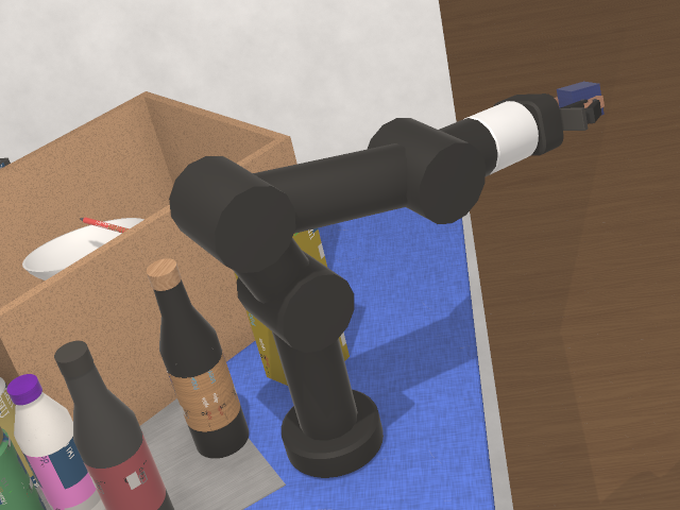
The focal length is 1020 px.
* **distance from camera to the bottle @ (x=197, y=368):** 101.6 cm
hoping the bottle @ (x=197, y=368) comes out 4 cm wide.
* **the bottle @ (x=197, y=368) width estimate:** 5.8 cm
